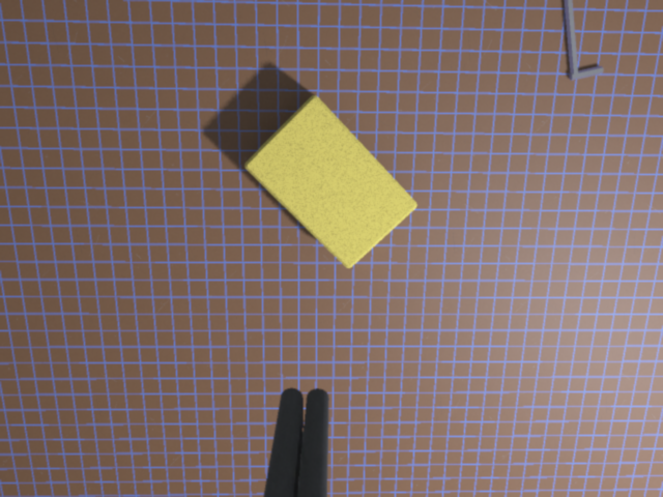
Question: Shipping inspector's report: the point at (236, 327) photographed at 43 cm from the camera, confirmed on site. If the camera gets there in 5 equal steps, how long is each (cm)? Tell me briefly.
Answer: It works out to 8.6 cm.

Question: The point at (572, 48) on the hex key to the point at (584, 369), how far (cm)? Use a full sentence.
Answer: As the crow flies, the point at (572, 48) on the hex key to the point at (584, 369) is 25.7 cm.

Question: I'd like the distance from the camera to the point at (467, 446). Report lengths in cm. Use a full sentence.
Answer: The distance between the lens and the point at (467, 446) is 46.8 cm.

